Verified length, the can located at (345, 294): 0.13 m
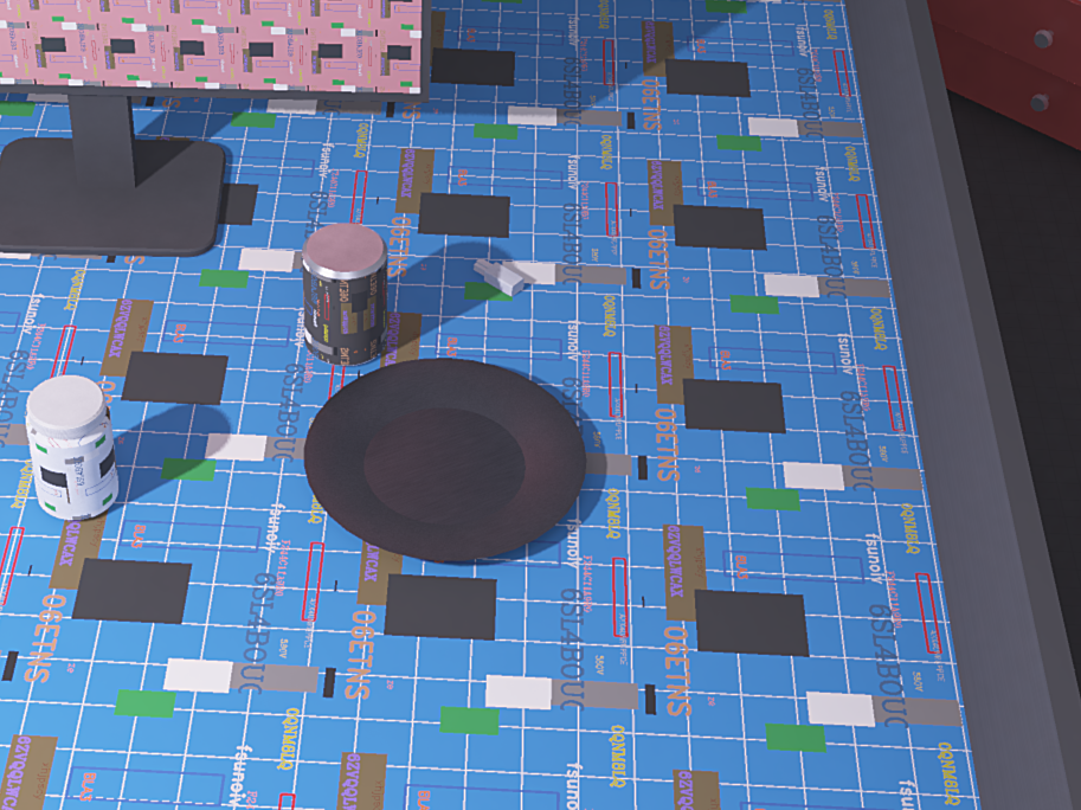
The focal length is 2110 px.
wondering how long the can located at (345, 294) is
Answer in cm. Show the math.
Actual span = 13.0 cm (from the question)
Answer: 13.0 cm
